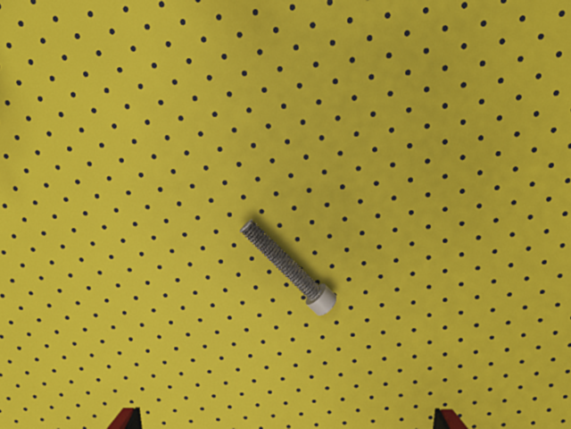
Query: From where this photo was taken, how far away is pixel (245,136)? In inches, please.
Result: 9.4
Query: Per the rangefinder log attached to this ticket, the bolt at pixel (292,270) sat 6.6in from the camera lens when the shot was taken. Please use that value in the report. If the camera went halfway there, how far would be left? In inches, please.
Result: 3.3
